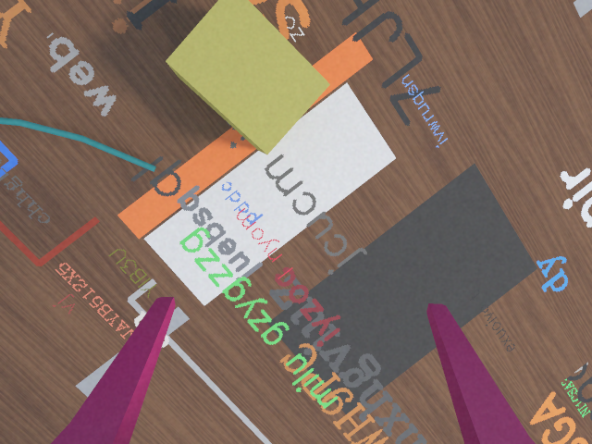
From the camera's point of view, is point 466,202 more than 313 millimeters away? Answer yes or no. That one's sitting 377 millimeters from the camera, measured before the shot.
yes
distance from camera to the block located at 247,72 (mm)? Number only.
254
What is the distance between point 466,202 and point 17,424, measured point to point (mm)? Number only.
424
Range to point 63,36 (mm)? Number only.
300
